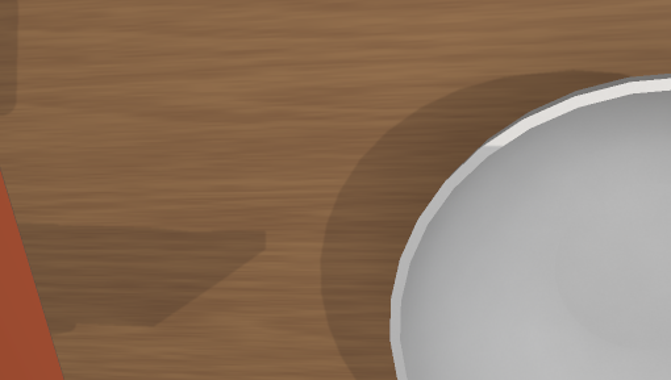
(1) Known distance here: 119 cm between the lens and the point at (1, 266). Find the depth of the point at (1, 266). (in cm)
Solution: 119
